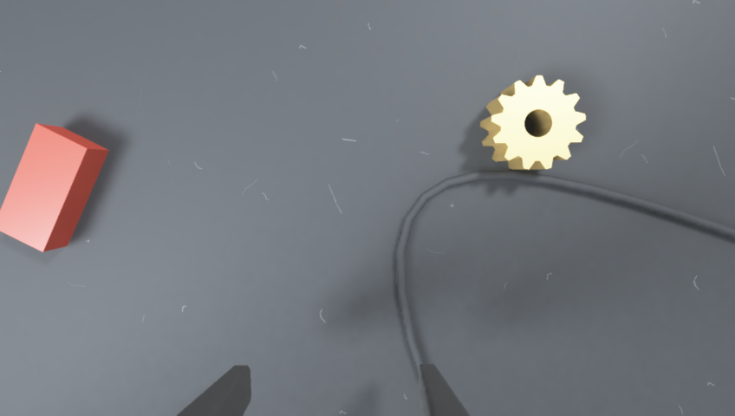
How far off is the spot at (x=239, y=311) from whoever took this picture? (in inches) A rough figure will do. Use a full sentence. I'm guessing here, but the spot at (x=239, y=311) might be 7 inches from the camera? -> The distance from the camera to the spot at (x=239, y=311) is 9 inches.
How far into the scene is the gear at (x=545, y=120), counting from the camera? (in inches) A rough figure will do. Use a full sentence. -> The distance between the lens and the gear at (x=545, y=120) is 7 inches.
